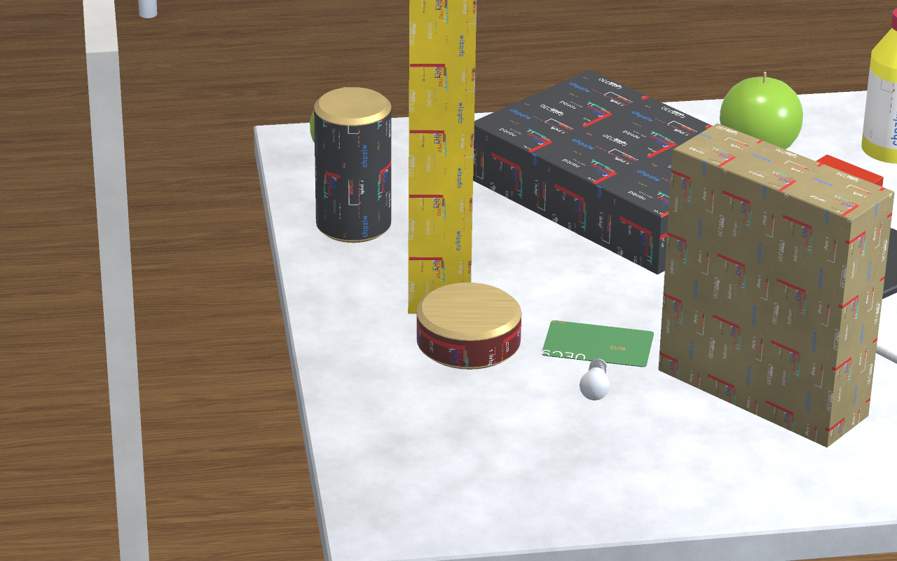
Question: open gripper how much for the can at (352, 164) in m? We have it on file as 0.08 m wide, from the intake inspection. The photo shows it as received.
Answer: 0.08

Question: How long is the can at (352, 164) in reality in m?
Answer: 0.16

